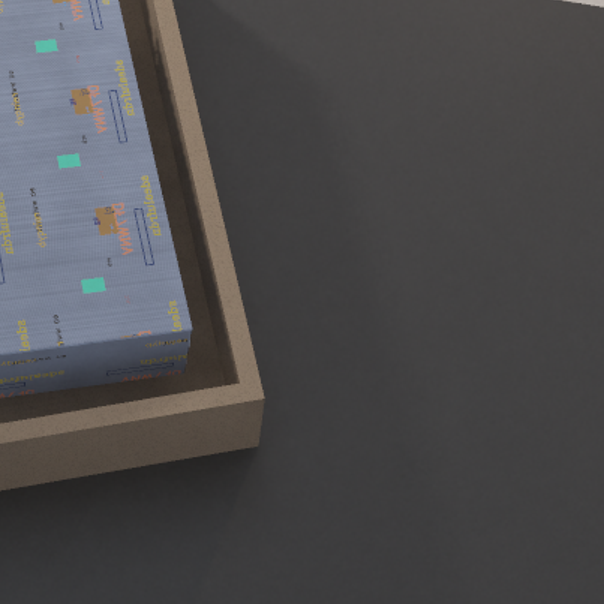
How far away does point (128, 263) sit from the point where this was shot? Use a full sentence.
The distance between the lens and point (128, 263) is 1.2 meters.
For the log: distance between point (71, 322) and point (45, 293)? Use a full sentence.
Measured in 3D, the distance from point (71, 322) to point (45, 293) is 0.026 meters.
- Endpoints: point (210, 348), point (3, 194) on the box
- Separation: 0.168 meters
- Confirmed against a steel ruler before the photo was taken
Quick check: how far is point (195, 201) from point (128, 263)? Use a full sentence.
The distance from point (195, 201) to point (128, 263) is 0.076 meters.
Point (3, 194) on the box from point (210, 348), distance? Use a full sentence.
The distance from point (3, 194) on the box to point (210, 348) is 0.168 meters.
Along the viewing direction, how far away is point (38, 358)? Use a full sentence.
Point (38, 358) has a depth from the camera of 1.151 meters.
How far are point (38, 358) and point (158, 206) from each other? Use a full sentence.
Taking depth into account, point (38, 358) and point (158, 206) are 0.127 meters apart.
